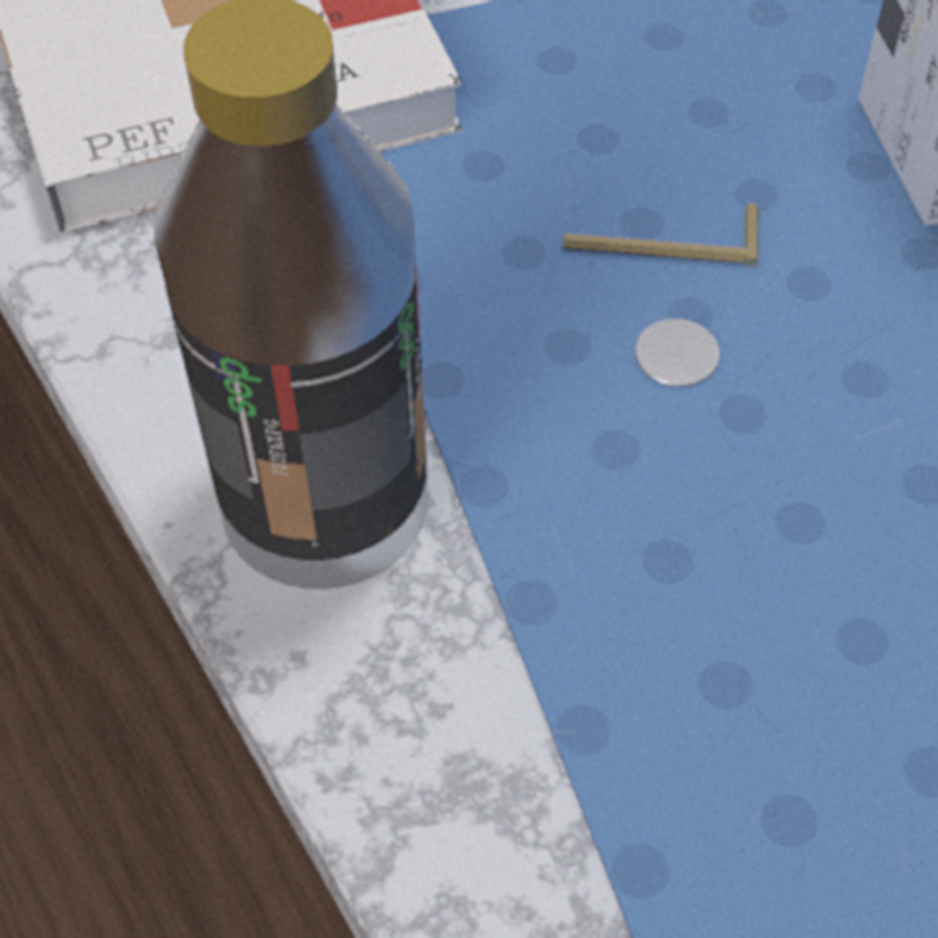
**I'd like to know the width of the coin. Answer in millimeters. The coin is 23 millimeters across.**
23

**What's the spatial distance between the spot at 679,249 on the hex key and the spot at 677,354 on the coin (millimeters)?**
38

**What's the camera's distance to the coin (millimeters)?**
462

